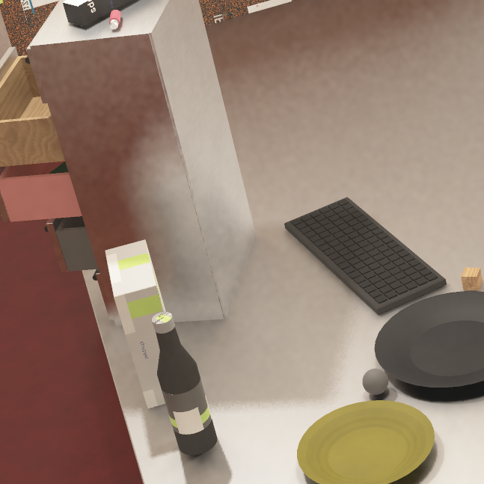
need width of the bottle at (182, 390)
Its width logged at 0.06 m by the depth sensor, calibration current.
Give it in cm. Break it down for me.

Real size = 6.0 cm (given)
Answer: 6.0 cm
